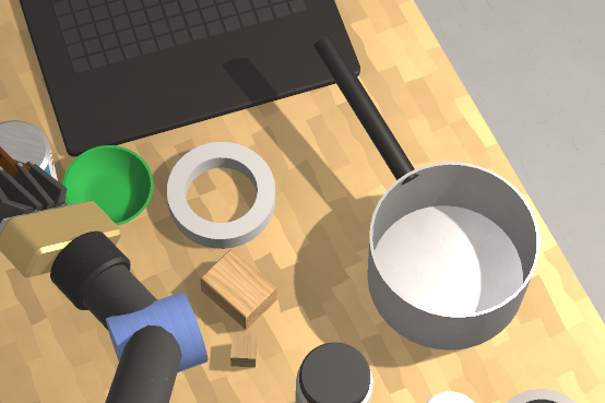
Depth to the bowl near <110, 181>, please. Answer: 6.5 ft.
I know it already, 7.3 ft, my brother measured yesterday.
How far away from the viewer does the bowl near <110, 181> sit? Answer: 7.3 ft.
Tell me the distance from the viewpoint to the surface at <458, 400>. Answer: 6.4 ft.
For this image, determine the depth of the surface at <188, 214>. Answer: 7.2 ft.
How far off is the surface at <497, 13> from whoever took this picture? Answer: 11.4 ft.
